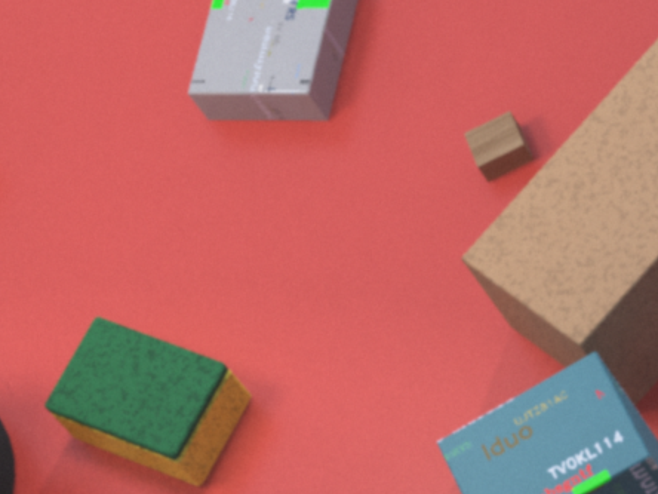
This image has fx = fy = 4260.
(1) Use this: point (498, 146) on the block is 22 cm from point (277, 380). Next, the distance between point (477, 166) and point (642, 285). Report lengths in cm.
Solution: 22
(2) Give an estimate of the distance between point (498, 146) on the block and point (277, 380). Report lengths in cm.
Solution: 22
